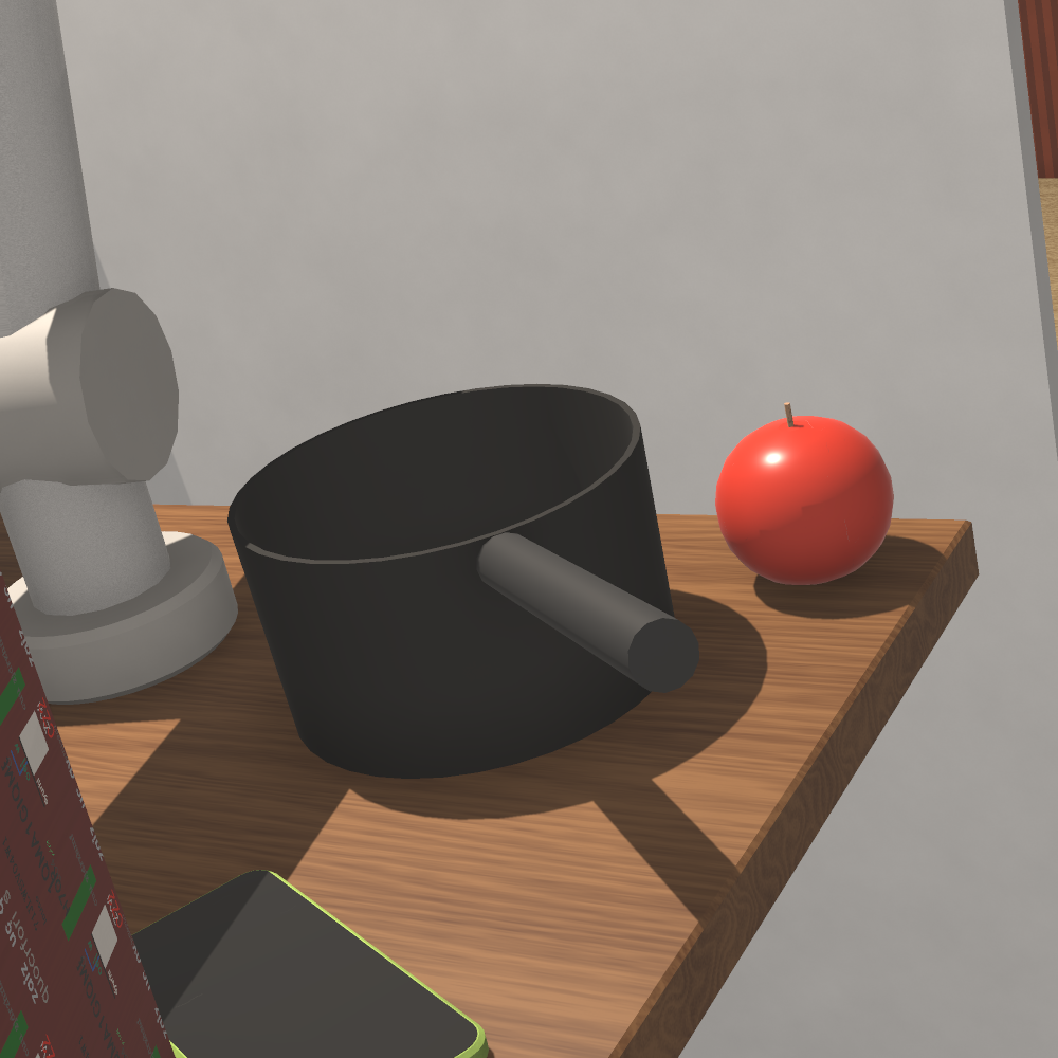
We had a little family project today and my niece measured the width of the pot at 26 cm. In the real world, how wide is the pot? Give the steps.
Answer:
Real size = 26.0 cm (your figure)
No estimate is needed, so the answer is 26.0 cm.
